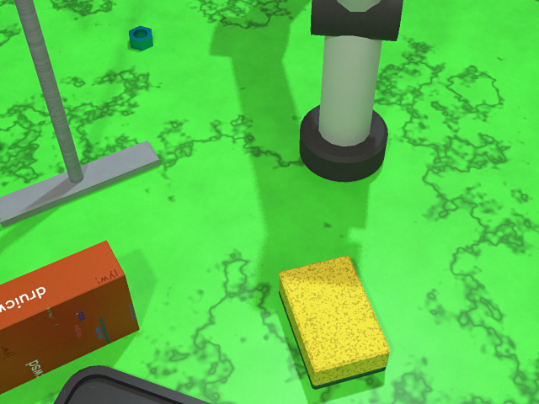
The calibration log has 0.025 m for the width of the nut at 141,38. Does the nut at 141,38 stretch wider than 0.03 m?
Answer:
Nope
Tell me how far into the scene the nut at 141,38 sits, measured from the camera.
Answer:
That's 0.843 m.
